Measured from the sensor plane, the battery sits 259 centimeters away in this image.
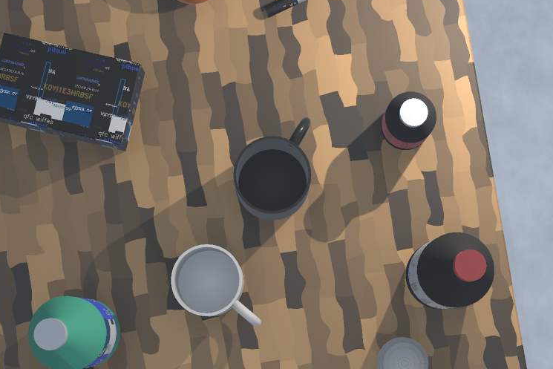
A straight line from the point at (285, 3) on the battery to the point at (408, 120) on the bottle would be 32 centimeters long.
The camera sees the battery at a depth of 259 centimeters.
